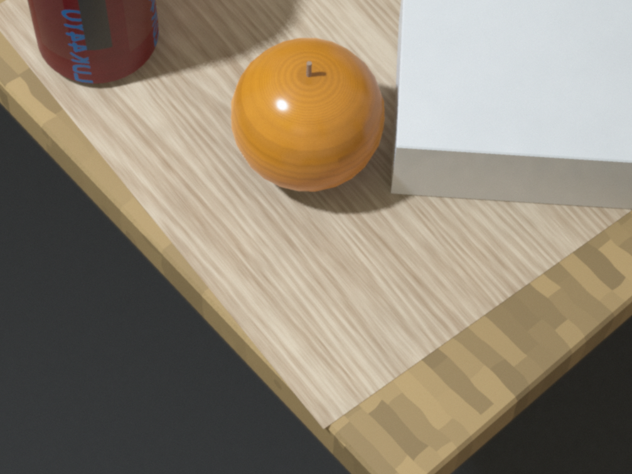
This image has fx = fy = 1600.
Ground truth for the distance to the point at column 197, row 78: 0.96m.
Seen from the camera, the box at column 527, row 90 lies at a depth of 0.9m.
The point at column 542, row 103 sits 0.89m from the camera.
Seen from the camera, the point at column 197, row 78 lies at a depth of 0.96m.
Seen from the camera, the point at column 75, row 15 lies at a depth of 0.89m.
